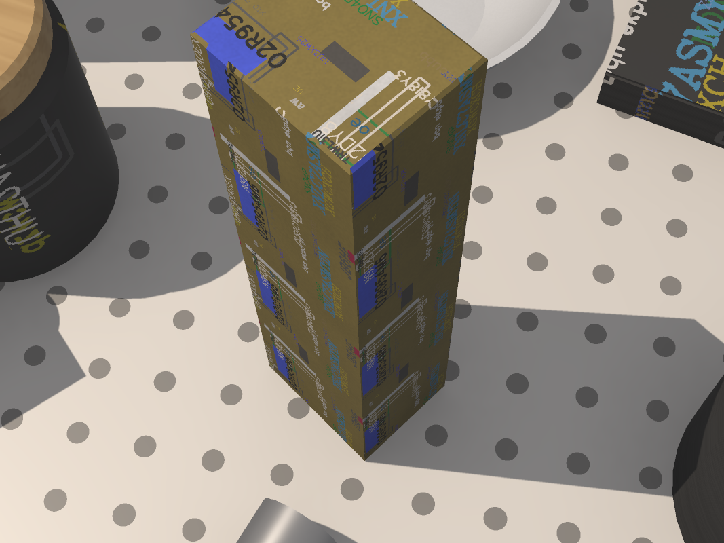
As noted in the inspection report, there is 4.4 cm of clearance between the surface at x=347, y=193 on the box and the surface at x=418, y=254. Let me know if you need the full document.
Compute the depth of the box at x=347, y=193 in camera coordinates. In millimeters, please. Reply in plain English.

174 mm from the camera.

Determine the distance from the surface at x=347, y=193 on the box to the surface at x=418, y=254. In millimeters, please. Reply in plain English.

44 mm

